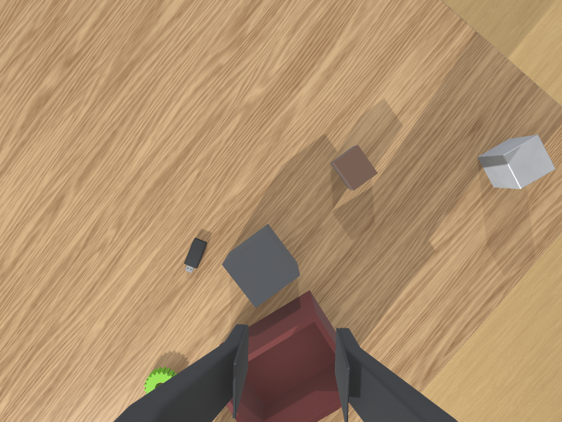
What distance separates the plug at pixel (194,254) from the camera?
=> 0.41 m
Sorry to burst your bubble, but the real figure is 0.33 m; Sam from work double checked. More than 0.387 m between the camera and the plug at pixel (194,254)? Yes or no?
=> no
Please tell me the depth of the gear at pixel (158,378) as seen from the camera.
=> 0.336 m
